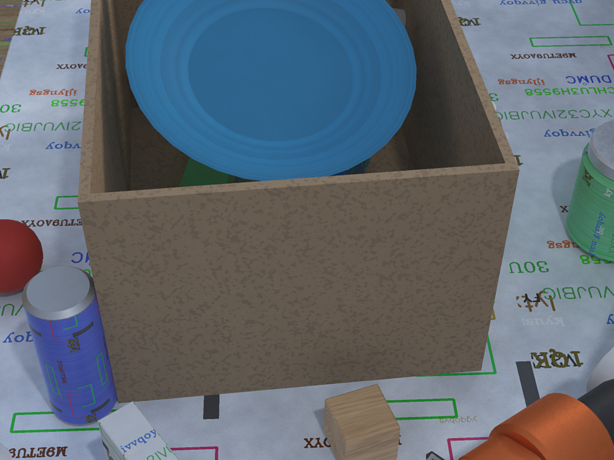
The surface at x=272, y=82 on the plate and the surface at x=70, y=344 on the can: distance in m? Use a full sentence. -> The Euclidean distance from the surface at x=272, y=82 on the plate to the surface at x=70, y=344 on the can measures 0.273 m.
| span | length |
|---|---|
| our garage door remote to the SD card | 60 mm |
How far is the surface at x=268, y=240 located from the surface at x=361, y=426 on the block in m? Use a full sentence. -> The Euclidean distance from the surface at x=361, y=426 on the block to the surface at x=268, y=240 measures 0.159 m.
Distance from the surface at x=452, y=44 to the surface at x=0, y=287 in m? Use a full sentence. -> The distance from the surface at x=0, y=287 to the surface at x=452, y=44 is 0.437 m.
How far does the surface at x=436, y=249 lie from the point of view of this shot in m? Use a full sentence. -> The camera depth at the surface at x=436, y=249 is 0.753 m.
